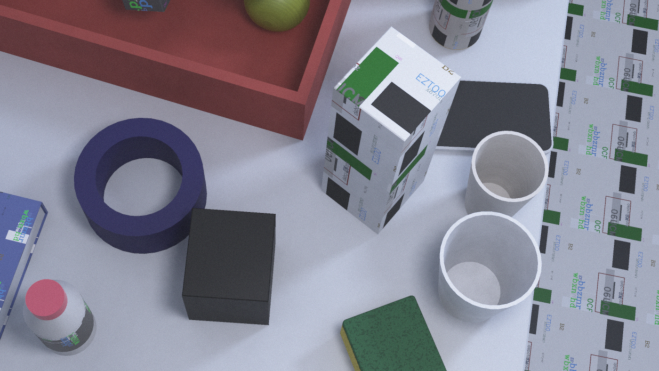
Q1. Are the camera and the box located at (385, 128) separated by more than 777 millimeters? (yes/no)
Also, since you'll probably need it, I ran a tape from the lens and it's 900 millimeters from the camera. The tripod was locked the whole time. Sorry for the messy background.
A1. Yes.

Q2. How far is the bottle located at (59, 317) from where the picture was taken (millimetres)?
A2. 966 millimeters.

